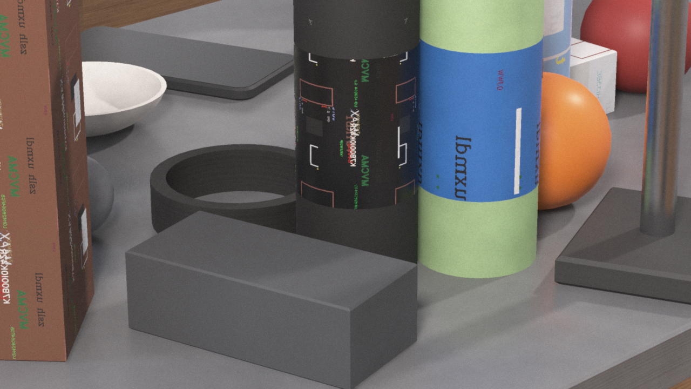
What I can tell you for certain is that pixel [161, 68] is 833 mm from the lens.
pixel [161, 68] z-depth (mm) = 833
